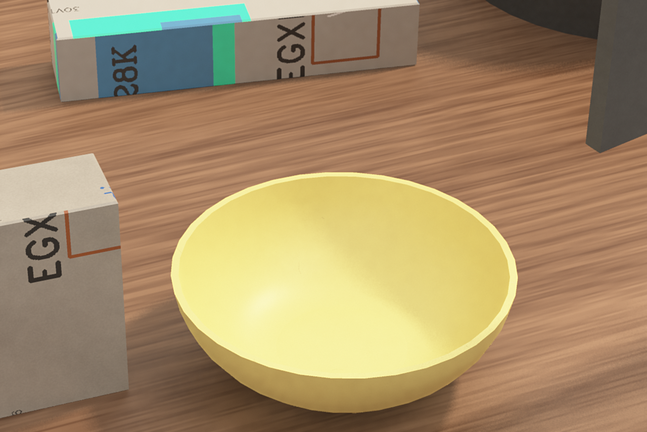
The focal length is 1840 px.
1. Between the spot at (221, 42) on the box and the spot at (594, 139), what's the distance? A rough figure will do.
29 cm
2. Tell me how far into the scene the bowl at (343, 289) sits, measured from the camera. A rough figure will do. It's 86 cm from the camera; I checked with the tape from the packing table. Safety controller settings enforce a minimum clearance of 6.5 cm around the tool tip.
86 cm
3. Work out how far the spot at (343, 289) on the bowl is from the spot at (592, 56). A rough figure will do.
27 cm
